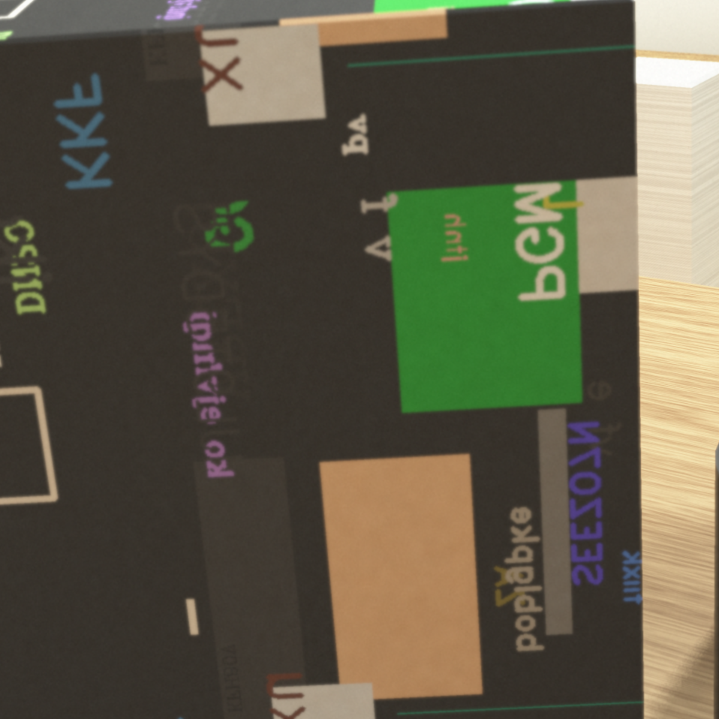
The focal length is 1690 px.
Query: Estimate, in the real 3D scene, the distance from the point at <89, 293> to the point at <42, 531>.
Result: 5 centimeters.
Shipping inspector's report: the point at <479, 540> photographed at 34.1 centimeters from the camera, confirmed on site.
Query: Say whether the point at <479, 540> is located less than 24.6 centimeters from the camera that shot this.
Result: No.
